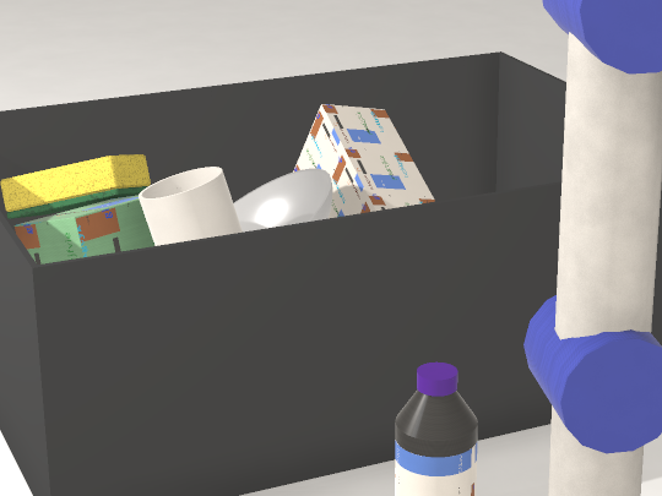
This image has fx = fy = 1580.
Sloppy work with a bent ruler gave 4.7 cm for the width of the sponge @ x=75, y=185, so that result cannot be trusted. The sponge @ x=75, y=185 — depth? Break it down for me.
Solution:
Physical size ≈ 3.7 cm
Edge pixels: (71, 165), (80, 205)
Size in the image = √((80 − 71)² + (205 − 165)²) = 41 px
Distance = focal length × physical size / size in the image = 1580 × 3.7 / 41 = 142.6 cm
